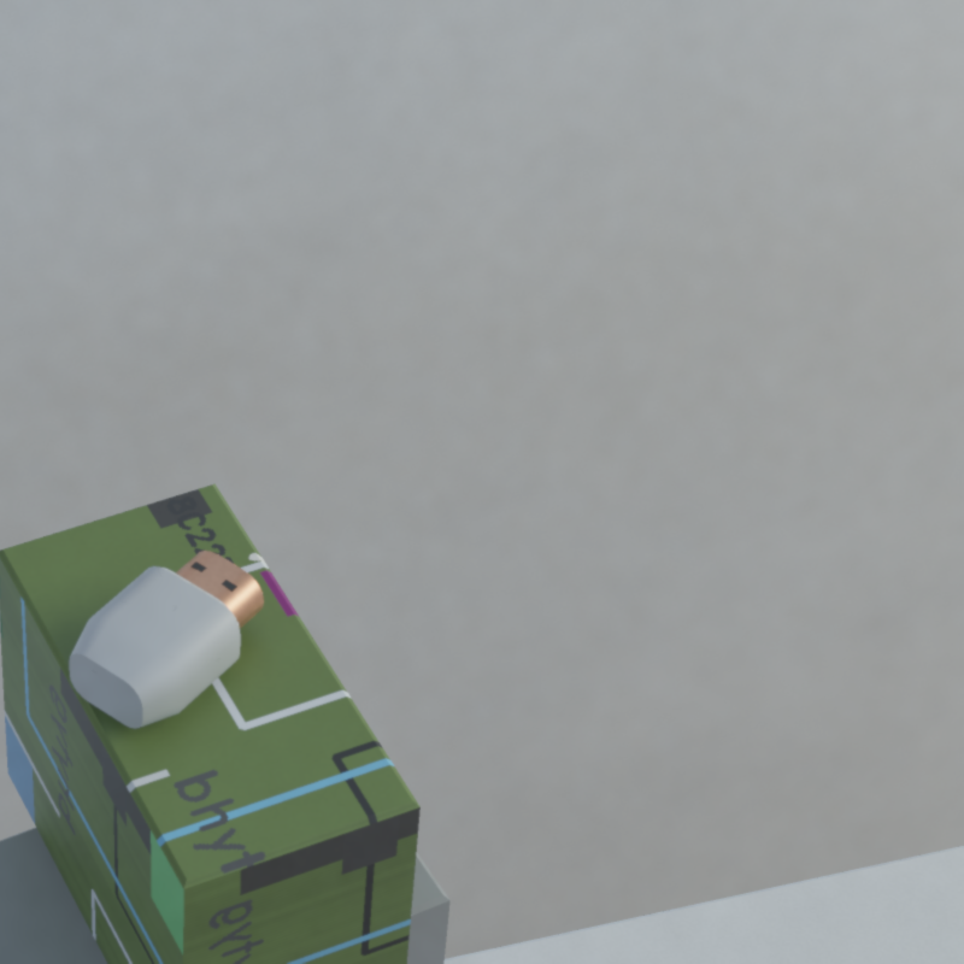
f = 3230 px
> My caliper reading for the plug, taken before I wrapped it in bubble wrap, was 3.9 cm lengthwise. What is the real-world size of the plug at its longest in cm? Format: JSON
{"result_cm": 3.9}
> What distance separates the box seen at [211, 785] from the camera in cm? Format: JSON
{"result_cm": 59.7}
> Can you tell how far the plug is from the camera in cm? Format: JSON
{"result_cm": 60}
